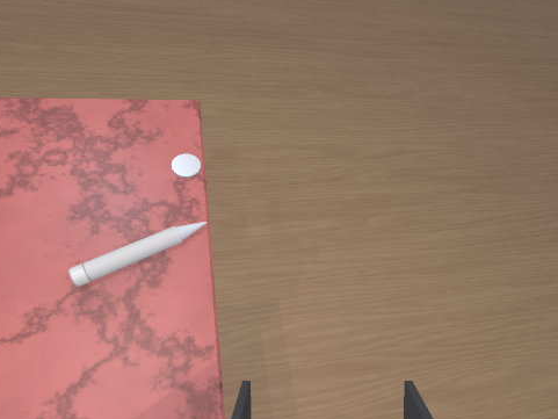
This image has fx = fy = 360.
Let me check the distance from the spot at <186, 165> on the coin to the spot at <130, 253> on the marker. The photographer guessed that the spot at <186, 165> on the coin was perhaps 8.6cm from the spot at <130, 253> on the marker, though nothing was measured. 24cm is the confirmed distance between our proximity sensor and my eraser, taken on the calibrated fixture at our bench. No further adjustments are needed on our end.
9.2cm

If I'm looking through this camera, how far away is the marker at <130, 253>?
25.3cm

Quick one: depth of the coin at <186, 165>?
31cm

